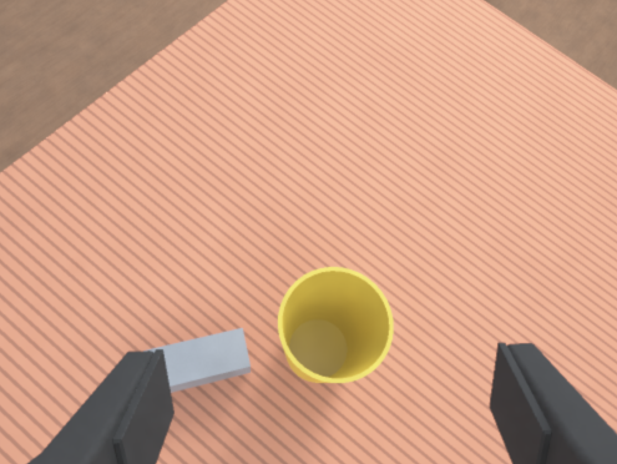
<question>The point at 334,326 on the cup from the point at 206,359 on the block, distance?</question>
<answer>About 11.9cm apart.</answer>
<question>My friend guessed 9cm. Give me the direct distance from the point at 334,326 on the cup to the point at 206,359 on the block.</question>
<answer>Estimated: 11.9cm.</answer>
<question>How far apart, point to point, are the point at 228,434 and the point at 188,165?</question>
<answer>Estimated: 25.4cm.</answer>
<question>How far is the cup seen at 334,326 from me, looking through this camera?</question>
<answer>Somewhere near 47cm.</answer>
